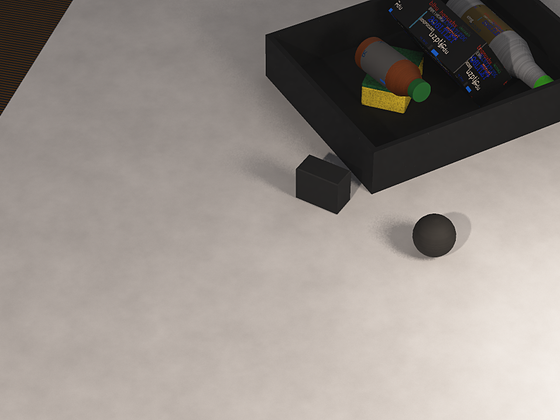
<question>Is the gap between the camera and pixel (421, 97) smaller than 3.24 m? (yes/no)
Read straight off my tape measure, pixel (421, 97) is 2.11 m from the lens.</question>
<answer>Yes.</answer>
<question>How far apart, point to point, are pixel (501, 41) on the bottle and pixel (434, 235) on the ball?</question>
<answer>0.42 m.</answer>
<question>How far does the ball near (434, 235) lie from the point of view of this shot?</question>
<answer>1.95 m.</answer>
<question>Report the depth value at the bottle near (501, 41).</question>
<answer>2.24 m.</answer>
